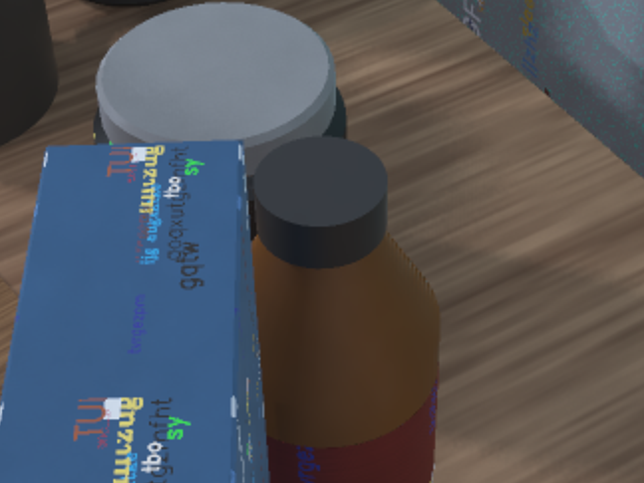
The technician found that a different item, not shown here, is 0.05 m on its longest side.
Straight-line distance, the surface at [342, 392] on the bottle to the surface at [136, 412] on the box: 0.108 m.
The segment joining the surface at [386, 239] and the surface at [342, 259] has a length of 0.02 m.
